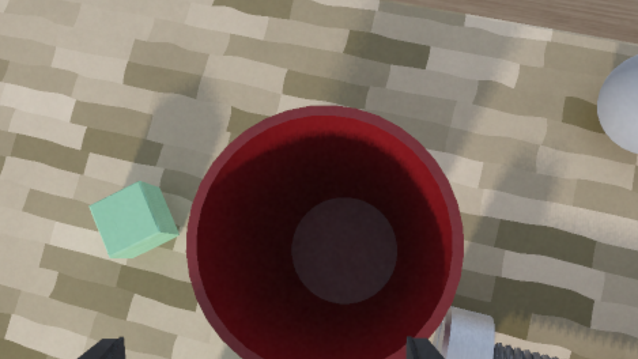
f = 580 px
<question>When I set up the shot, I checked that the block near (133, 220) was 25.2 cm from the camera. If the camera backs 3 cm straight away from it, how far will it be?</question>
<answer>28.2 cm.</answer>
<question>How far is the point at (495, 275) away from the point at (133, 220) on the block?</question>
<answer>Roughly 16.1 cm.</answer>
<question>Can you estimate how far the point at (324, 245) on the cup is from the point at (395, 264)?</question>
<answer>Roughly 3.3 cm.</answer>
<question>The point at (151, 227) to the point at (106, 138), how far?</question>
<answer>Roughly 6.4 cm.</answer>
